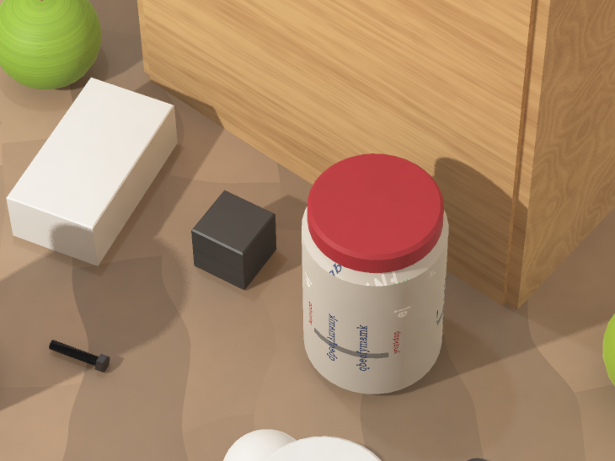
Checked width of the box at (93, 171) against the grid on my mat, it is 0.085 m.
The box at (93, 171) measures 0.085 m across.
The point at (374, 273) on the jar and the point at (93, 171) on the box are 0.289 m apart.
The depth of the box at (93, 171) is 1.632 m.
